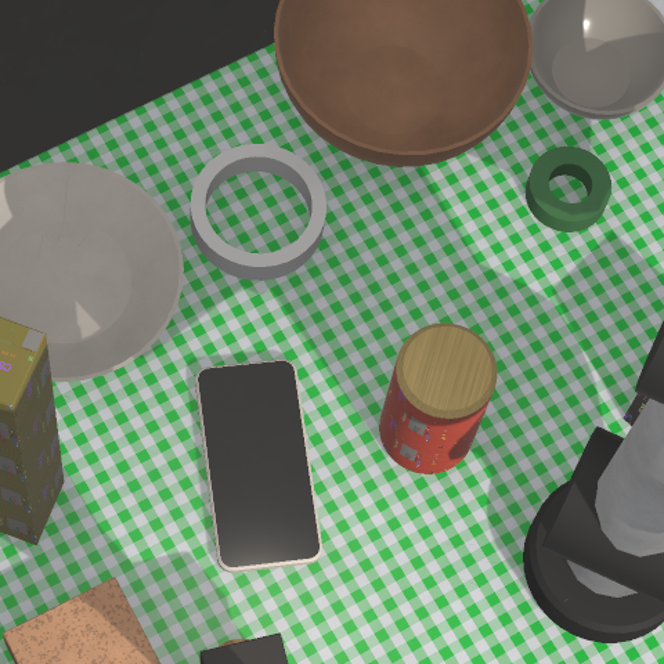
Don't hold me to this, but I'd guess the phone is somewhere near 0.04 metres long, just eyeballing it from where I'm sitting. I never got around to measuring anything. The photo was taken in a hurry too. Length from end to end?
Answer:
0.15 metres
